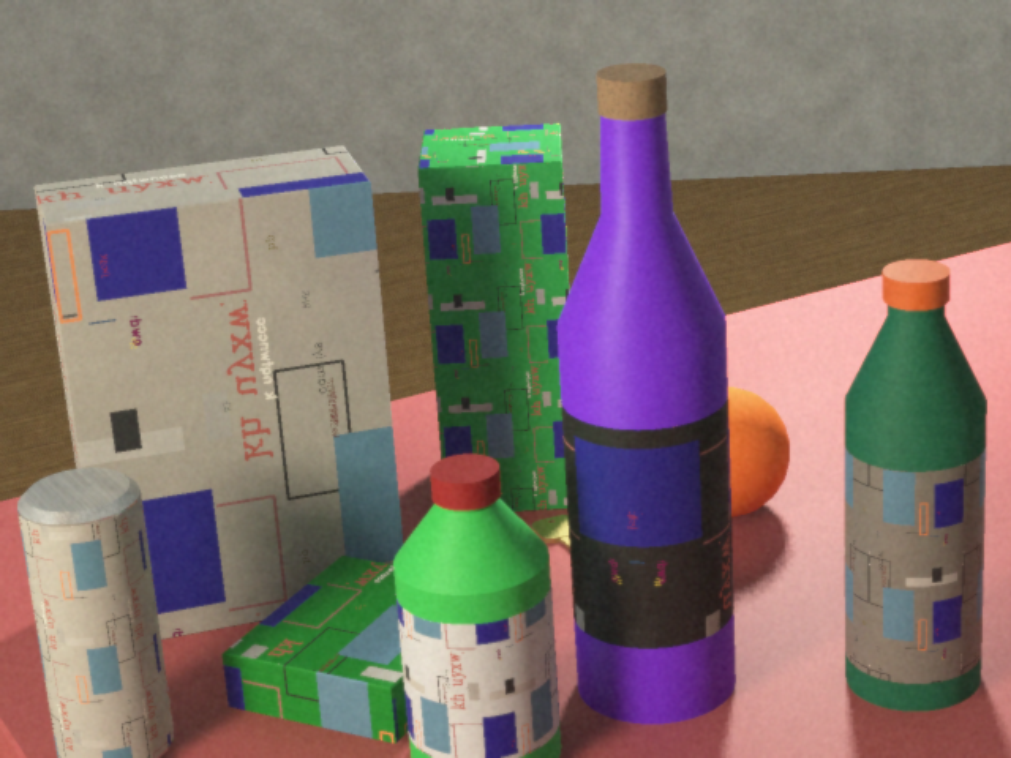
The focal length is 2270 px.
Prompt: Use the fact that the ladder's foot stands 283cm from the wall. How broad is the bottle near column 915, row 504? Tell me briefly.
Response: Just about 6.3cm.

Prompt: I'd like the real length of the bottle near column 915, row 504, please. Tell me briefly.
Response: Looks like 21.3cm.

